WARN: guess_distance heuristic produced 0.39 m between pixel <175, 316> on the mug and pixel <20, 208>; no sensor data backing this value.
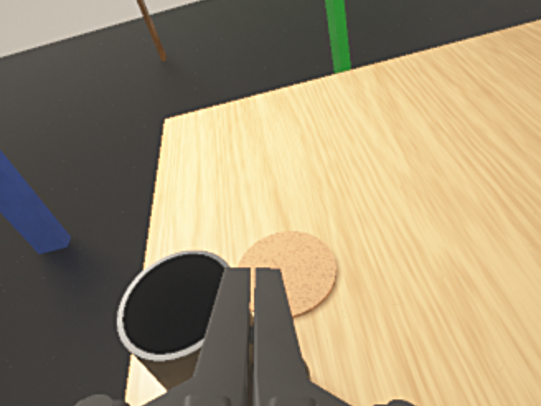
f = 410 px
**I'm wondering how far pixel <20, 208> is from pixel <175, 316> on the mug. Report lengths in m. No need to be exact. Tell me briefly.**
approx 1.7 m

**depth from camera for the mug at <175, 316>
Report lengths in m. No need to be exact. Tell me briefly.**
About 0.29 m.

